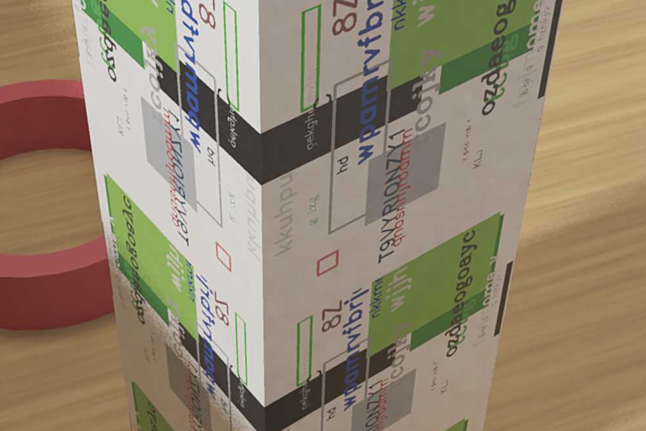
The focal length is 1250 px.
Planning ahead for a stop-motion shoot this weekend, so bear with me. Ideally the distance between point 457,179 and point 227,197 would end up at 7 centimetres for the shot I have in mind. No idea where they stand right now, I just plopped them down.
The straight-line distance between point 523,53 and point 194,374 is 10 centimetres.
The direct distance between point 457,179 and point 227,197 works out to 5 centimetres.
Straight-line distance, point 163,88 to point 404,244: 6 centimetres.
